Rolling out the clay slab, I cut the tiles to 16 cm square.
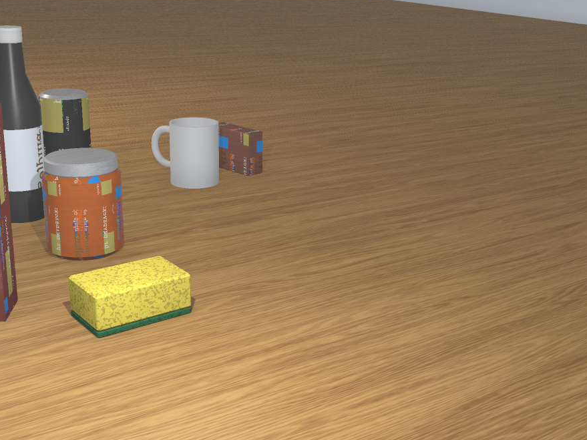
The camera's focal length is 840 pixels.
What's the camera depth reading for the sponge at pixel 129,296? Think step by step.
Actual span ≈ 10.7 cm
Edges: (72, 309), (190, 283)
Span in pixels = √((190 − 72)² + (309 − 283)²) = 121 px
Depth = focal length × actual span / span in pixels = 840 × 10.7 / 121 = 74.3 cm
